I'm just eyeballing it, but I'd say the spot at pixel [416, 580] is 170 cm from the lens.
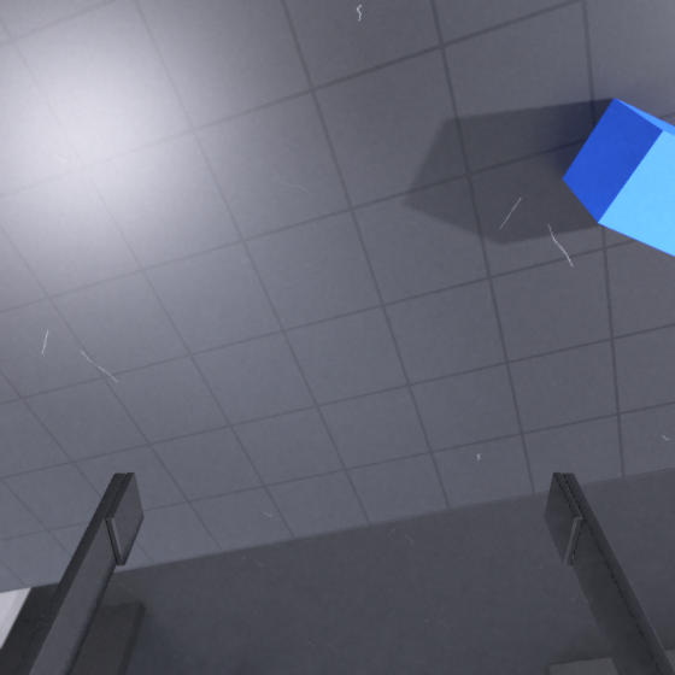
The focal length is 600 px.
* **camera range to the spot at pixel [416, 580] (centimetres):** 158
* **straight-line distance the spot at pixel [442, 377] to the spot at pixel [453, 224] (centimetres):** 9
